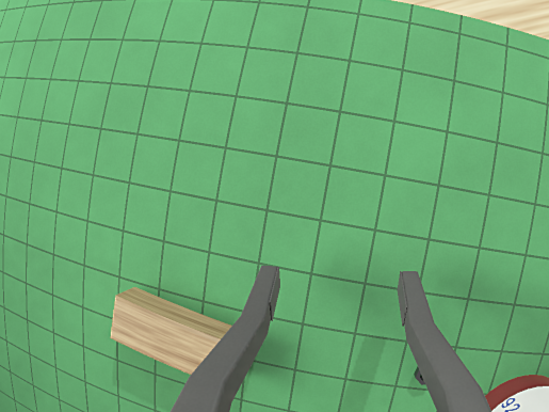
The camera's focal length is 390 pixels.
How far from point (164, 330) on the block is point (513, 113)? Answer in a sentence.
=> That's roughly 0.196 m.
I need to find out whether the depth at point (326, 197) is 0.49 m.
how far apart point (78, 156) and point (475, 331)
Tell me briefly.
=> roughly 0.233 m
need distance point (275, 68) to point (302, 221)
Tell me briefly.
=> About 0.074 m apart.
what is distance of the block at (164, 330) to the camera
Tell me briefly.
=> Roughly 0.174 m from the viewpoint.
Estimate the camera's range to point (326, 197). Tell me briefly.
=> Close to 0.178 m.
